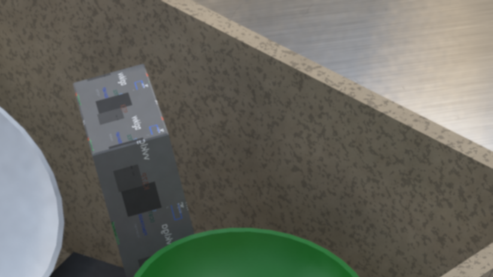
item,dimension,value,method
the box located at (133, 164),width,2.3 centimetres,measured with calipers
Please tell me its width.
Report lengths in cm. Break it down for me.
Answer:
Real size: about 2.3 cm, as given
Answer: 2.3 cm
